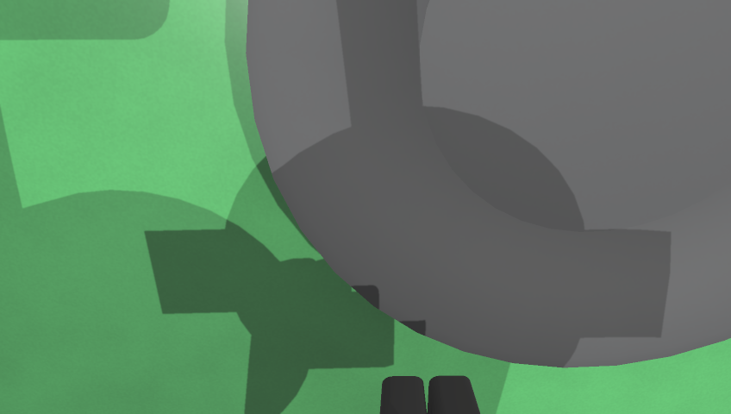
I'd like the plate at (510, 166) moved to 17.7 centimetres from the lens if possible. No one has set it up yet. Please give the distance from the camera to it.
Approx. 13.7 centimetres.
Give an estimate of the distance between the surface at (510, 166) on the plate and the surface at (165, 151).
Approx. 7.7 centimetres.
